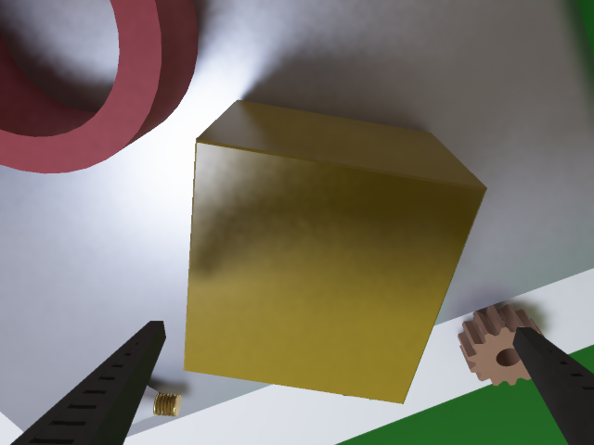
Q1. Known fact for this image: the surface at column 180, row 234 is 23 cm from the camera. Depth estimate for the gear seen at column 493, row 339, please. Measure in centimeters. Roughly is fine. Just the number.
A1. 23

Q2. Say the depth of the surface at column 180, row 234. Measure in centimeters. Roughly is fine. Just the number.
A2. 23

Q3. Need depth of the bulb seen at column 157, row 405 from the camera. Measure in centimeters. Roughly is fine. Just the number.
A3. 27

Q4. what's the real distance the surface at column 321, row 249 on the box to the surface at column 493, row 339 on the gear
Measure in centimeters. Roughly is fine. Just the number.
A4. 14

